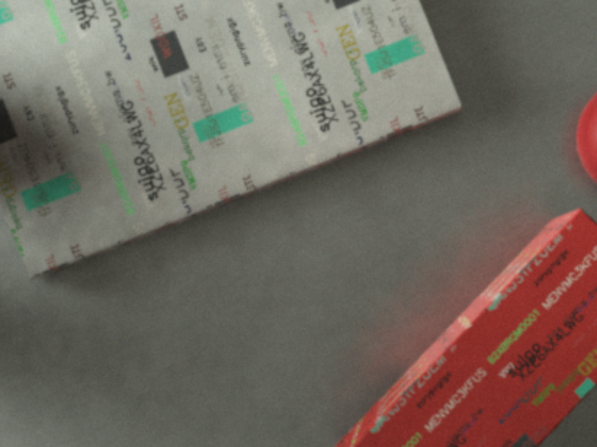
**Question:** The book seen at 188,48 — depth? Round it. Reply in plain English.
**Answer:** I'd estimate 120 cm.

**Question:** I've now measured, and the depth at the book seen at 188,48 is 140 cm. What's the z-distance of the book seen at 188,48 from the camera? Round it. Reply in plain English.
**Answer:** Depth: 140 cm.

